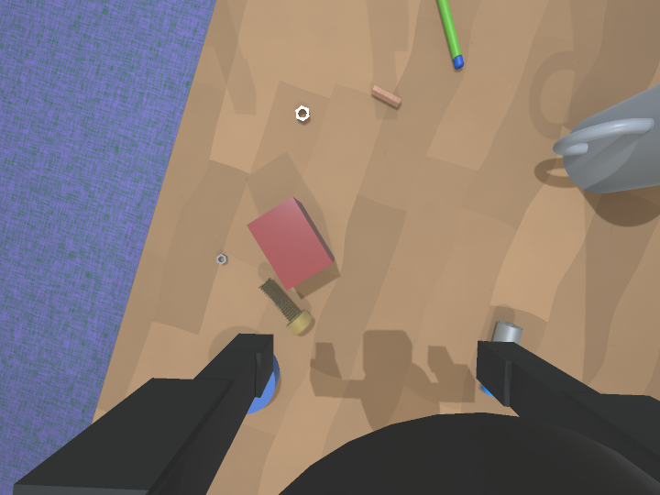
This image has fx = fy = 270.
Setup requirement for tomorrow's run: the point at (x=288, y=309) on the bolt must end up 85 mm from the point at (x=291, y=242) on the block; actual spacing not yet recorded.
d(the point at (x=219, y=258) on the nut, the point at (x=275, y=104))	169 mm
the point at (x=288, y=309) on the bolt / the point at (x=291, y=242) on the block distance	74 mm
